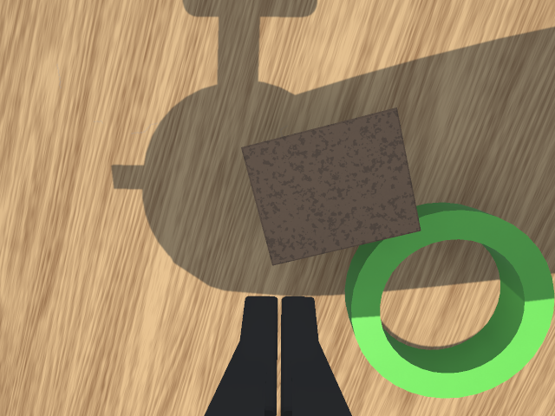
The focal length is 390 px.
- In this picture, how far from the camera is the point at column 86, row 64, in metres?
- In camera coordinates, the point at column 86, row 64 has a depth of 0.214 m.
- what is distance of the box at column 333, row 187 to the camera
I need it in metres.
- The box at column 333, row 187 sits 0.168 m from the camera.
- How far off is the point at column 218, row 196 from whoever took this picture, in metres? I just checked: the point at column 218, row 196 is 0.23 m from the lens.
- Measured from the camera, the point at column 218, row 196 is 0.23 m away.
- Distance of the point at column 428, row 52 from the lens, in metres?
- Measured from the camera, the point at column 428, row 52 is 0.213 m away.
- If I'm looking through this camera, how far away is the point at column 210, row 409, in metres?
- The point at column 210, row 409 sits 0.071 m from the camera.
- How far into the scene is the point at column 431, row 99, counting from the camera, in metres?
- The point at column 431, row 99 sits 0.217 m from the camera.
